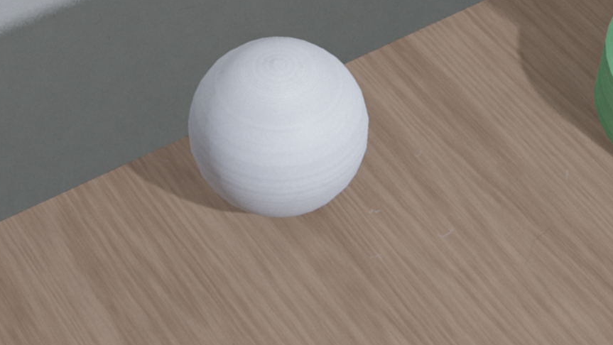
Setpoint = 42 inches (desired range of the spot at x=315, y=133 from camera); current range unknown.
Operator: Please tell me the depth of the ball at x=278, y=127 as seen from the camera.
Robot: 20.7 inches
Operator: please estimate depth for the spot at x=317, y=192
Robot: 21.3 inches
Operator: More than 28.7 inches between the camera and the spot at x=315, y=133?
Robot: no
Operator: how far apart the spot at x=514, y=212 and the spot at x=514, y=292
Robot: 1.5 inches
